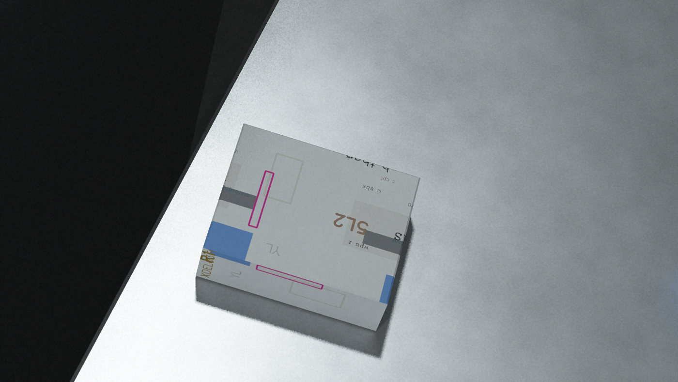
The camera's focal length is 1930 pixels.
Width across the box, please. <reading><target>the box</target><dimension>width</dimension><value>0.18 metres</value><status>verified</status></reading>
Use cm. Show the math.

Real size ≈ 18.0 cm (from the question)
There's nothing to calculate: the width is 18.0 cm.
